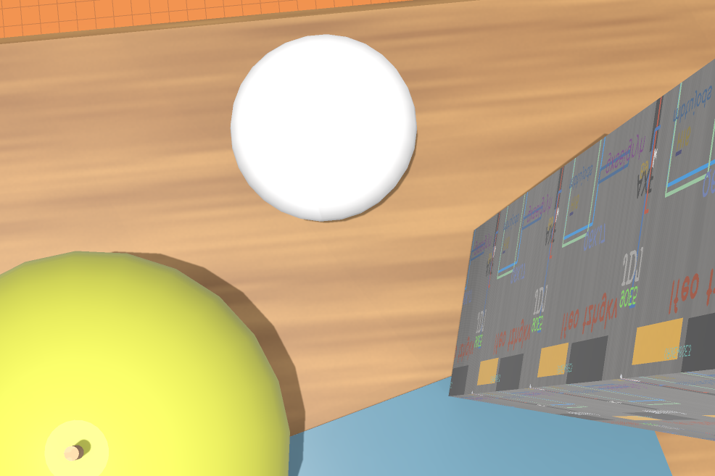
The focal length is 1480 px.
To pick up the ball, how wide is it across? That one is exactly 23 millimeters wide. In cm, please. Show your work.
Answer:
Physical size ≈ 2.3 cm (your figure)
Answer: 2.3 cm
